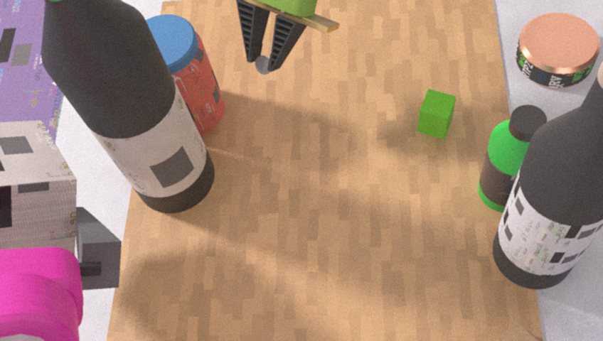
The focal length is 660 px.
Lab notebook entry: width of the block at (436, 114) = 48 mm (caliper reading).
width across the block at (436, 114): 48 mm
